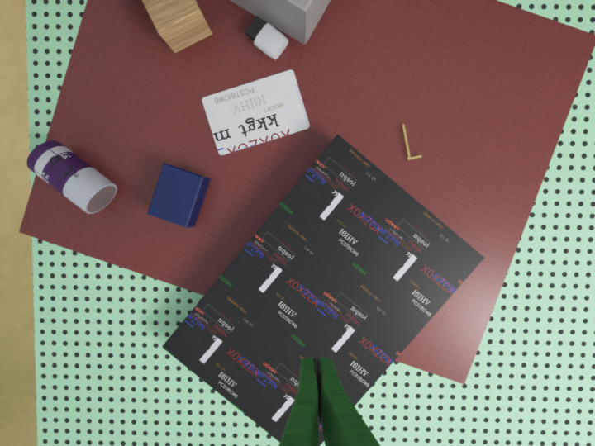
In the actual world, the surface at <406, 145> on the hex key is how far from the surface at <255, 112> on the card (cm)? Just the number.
13.8
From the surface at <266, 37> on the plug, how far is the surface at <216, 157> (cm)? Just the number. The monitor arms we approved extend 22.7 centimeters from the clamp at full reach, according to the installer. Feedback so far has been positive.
11.1
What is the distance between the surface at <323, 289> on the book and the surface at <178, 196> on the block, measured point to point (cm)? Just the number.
14.5
